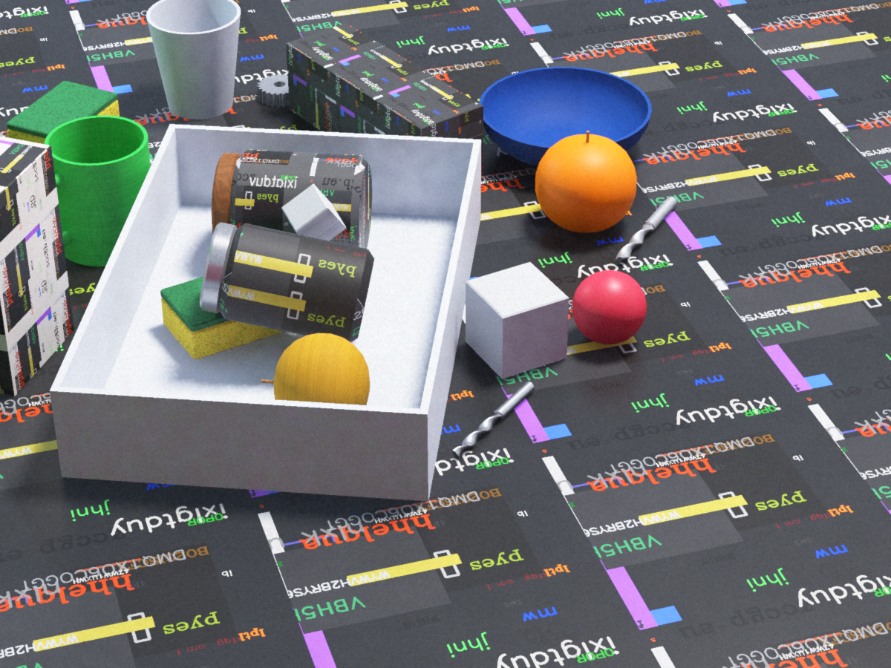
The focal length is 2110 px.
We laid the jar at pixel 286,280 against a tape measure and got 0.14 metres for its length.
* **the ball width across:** 0.07 metres
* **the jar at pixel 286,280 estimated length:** 0.14 metres
